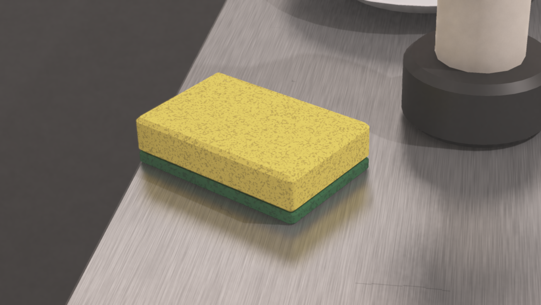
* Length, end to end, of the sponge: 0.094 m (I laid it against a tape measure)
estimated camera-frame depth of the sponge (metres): 0.465
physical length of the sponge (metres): 0.094
